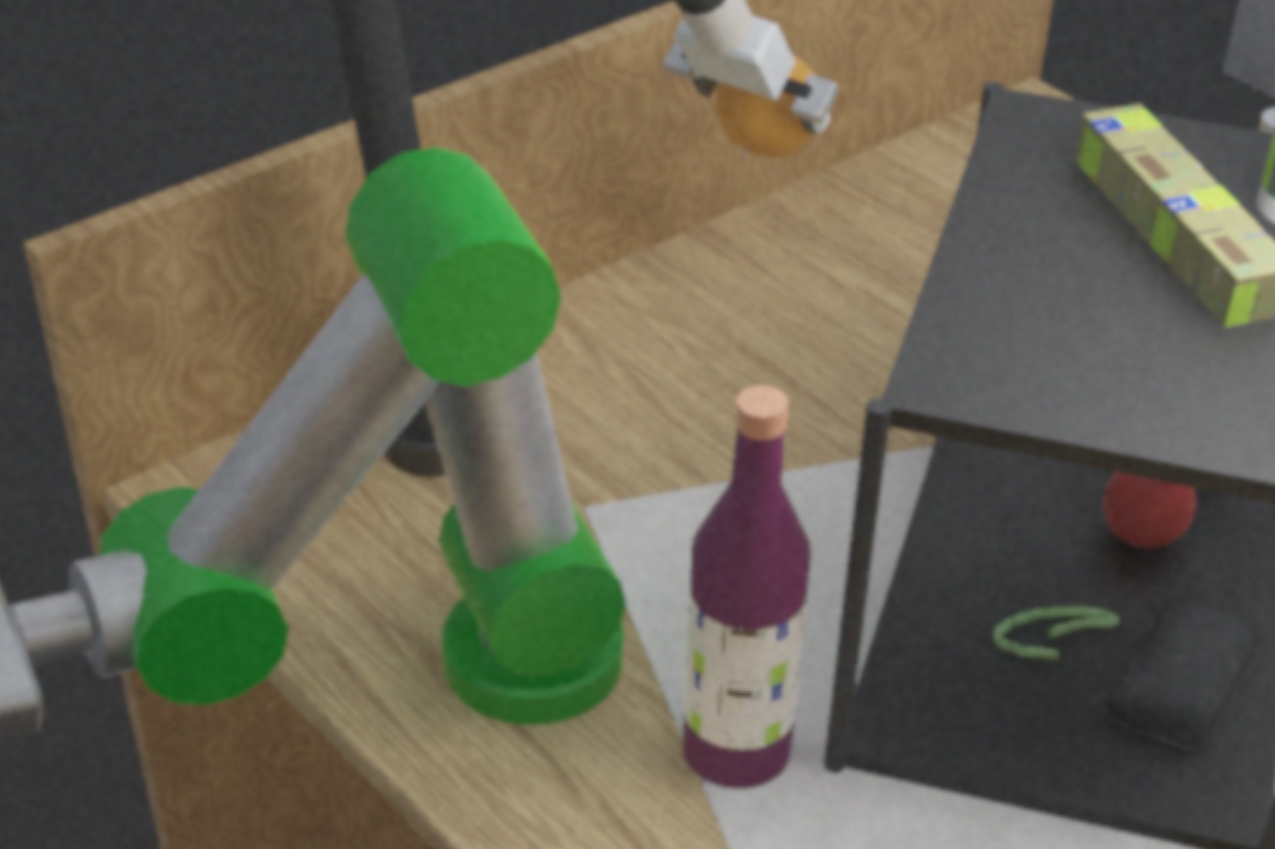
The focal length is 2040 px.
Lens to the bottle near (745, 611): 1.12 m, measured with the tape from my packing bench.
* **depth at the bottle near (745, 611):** 1.12 m
